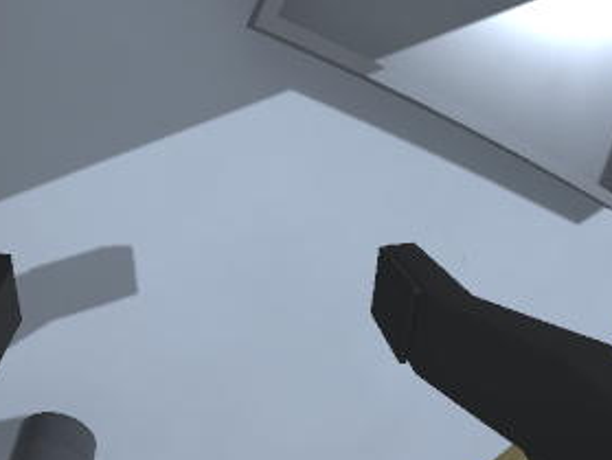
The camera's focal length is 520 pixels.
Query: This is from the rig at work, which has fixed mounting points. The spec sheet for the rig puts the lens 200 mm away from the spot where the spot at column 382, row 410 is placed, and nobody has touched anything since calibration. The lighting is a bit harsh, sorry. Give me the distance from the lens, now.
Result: 200 mm.
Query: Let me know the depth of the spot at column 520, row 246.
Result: 189 mm.
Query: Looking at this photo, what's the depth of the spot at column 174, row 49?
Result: 132 mm.
